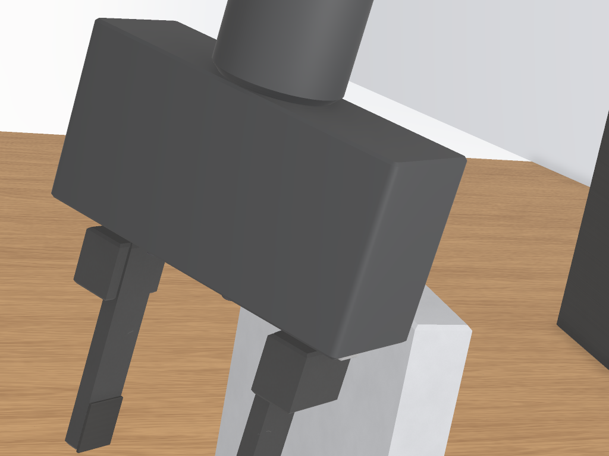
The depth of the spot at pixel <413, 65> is 221.1 in.
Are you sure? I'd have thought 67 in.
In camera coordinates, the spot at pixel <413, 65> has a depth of 221.1 in.
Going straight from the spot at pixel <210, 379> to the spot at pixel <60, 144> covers 59.4 in.
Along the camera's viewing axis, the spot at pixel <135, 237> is 20.1 in out.
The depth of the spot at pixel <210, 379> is 127.4 in.
